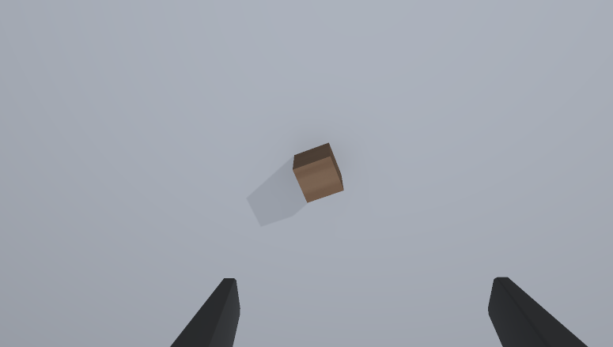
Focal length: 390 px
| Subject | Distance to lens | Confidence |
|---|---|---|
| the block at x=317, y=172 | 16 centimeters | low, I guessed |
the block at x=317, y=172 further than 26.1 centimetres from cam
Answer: no
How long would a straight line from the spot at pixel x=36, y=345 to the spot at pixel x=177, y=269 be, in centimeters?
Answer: 13.6 centimetres
